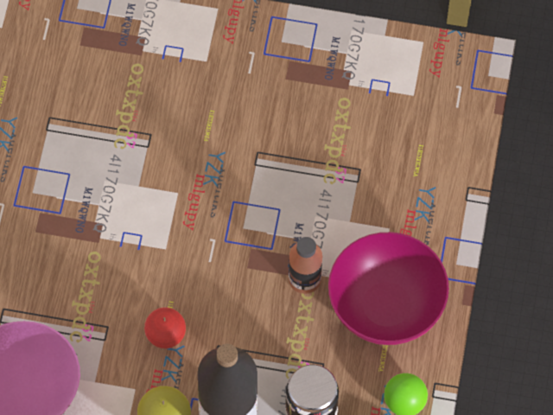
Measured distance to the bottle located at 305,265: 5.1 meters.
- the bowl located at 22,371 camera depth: 5.1 meters
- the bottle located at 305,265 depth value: 5.1 meters
